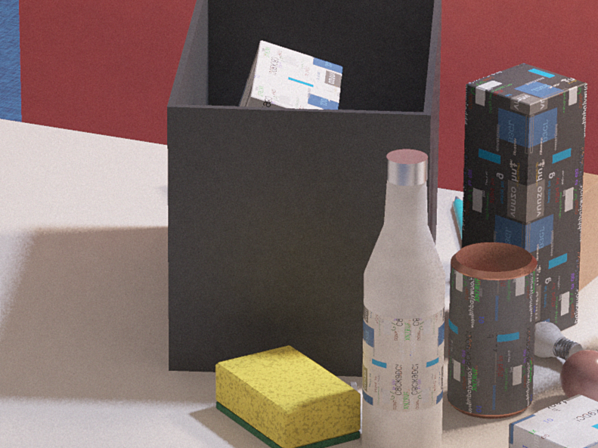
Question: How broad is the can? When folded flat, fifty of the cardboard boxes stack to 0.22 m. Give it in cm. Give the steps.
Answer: Depth ≈ 284.4 cm
Endpoints: (448, 329), (534, 331)
Size in pixels = √((534 - 448)² + (331 - 329)²) = 86 px
Focal length ≈ 3750 px
Real size = depth × size in pixels / focal length = 284.4 × 86 / 3750 = 6.5 cm
